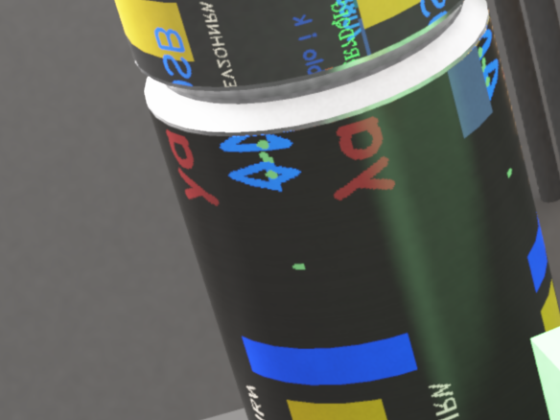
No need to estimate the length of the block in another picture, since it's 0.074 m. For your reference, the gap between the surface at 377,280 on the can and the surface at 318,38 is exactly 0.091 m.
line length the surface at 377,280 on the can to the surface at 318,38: 0.091 m
